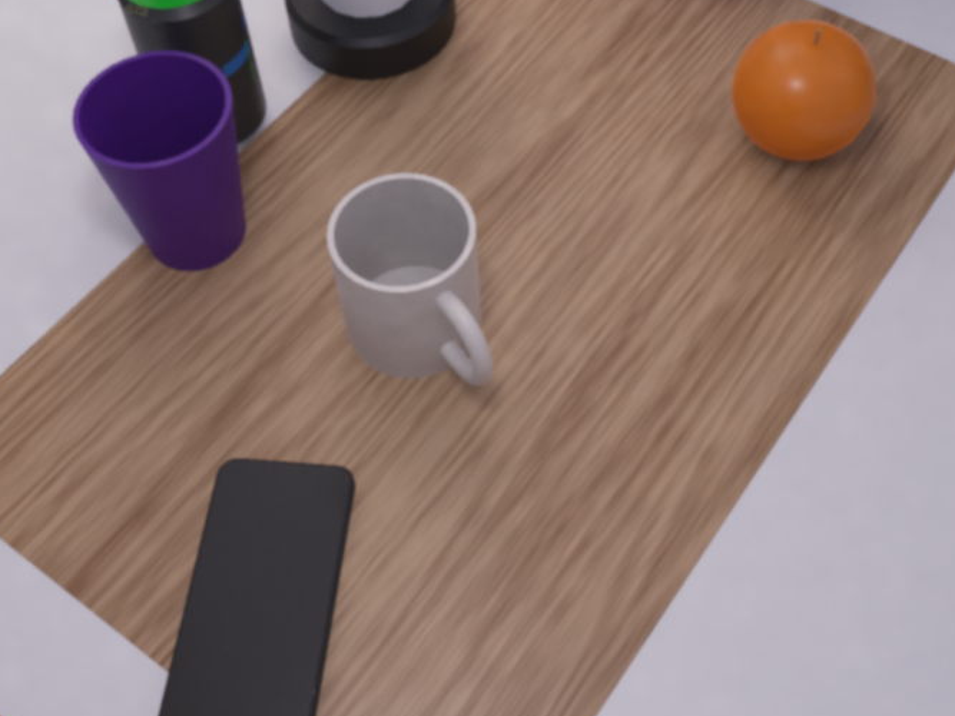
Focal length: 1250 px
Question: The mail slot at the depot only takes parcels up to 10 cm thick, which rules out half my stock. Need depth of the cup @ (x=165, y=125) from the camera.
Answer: 68.2 cm

